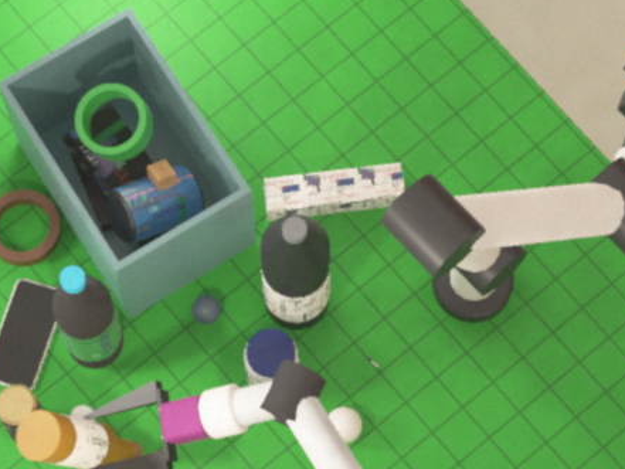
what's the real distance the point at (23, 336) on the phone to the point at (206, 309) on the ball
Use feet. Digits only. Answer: 0.8
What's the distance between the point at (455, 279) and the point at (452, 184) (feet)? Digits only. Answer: 0.6
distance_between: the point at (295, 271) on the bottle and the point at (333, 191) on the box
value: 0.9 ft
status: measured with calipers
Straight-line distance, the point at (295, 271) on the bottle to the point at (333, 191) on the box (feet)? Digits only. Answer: 0.9
